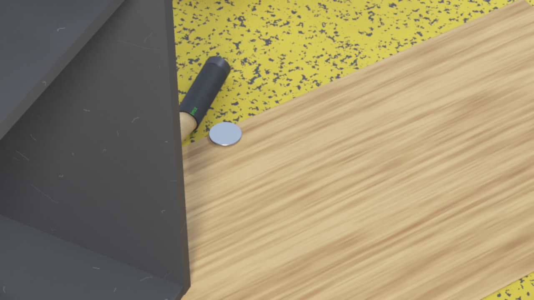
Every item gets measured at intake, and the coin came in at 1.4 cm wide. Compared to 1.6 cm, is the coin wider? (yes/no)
no

